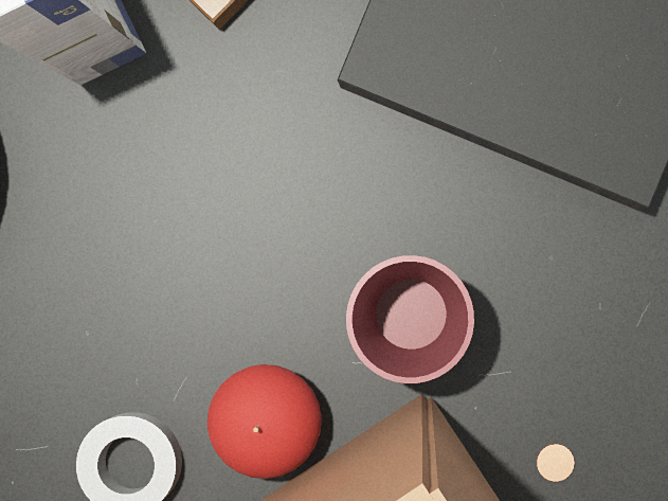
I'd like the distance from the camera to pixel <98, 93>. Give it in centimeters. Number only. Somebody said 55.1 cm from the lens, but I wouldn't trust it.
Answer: 76
